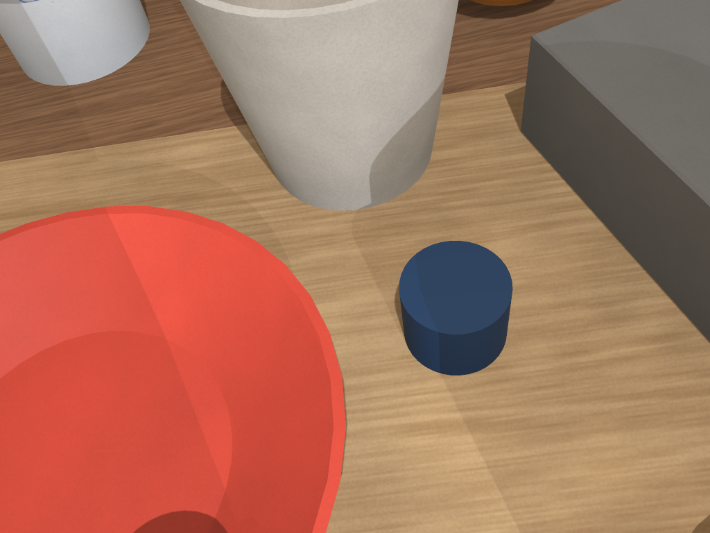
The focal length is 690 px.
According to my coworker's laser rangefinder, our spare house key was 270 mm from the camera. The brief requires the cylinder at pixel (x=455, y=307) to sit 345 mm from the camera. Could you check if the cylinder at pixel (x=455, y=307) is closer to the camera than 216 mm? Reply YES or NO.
YES
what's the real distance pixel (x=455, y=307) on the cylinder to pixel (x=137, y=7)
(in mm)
210
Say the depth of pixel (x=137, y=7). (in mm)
300
